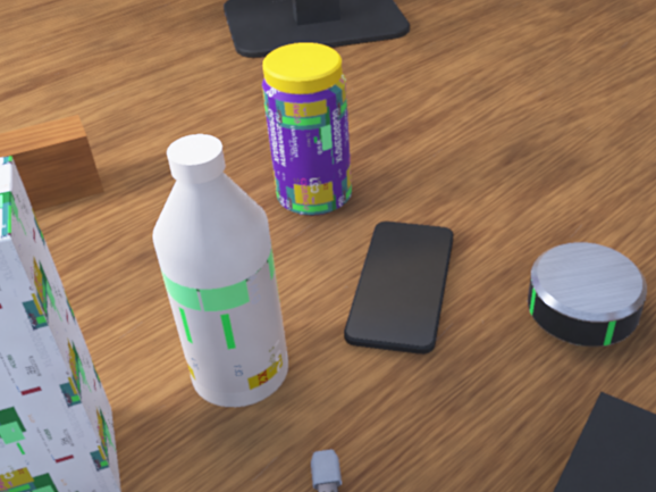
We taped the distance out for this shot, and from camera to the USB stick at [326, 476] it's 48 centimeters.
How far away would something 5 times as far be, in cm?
240 centimeters
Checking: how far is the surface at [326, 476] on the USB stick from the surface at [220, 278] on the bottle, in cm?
About 14 centimeters
